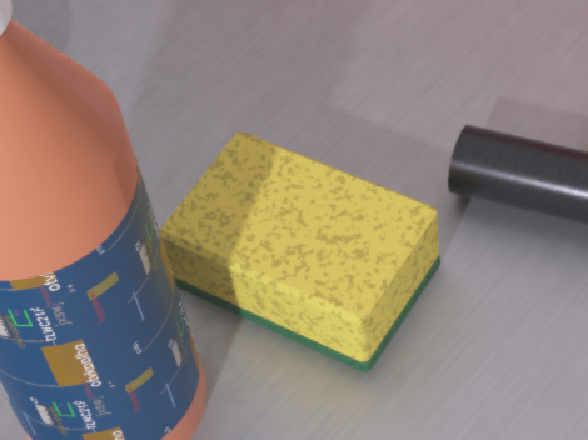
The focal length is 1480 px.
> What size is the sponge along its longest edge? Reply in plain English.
Maybe 3.6 inches.
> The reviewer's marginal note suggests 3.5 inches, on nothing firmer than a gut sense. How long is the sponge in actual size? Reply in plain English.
Somewhere around 3.6 inches.
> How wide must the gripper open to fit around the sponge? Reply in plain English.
roughly 2.5 inches
